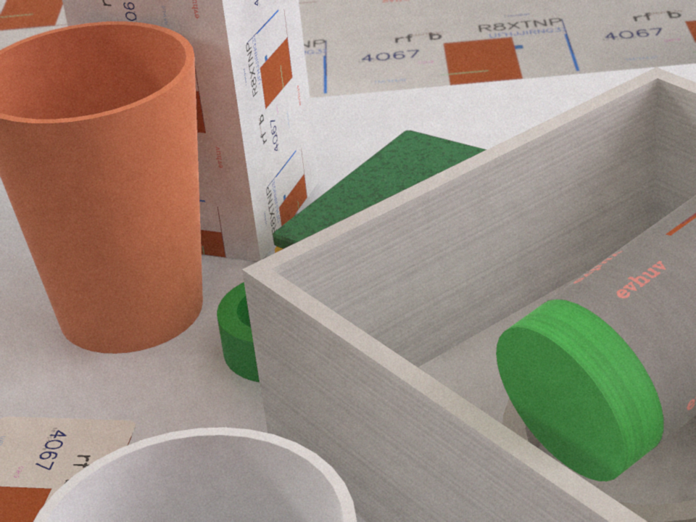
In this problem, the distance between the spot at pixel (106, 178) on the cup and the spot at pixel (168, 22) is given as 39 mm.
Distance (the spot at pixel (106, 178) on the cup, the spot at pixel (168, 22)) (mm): 39
